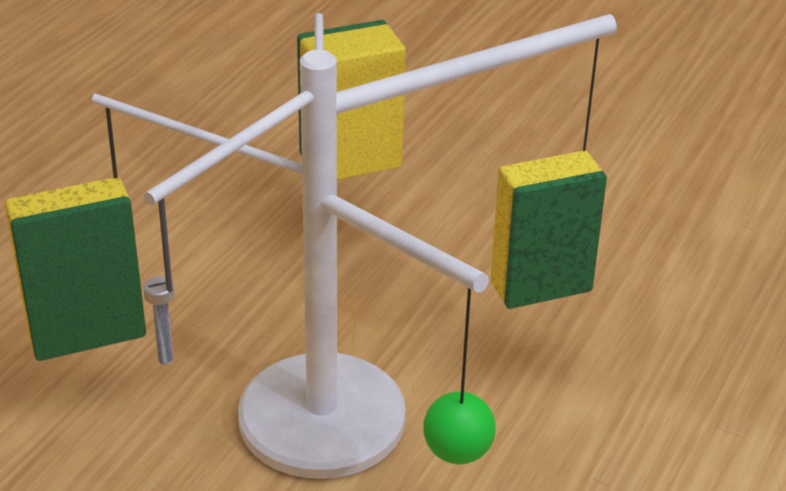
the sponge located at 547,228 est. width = 0.06 meters.
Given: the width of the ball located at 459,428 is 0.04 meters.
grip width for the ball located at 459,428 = 0.04 meters.
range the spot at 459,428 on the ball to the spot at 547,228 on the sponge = 0.15 meters.
